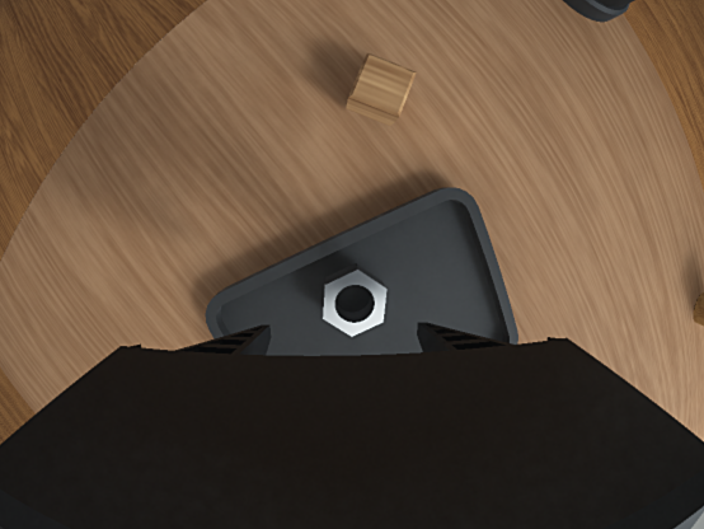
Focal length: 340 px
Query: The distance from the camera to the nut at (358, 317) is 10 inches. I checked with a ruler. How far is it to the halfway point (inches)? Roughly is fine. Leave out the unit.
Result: 5
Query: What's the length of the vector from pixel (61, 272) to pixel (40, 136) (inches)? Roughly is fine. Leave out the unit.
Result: 73
